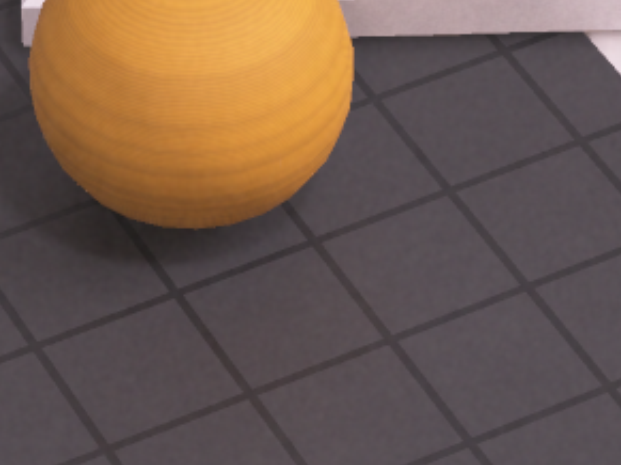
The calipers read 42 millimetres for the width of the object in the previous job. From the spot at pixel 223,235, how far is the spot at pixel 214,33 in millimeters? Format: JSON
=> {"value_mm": 51}
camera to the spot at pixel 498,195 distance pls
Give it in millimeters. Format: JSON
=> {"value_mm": 847}
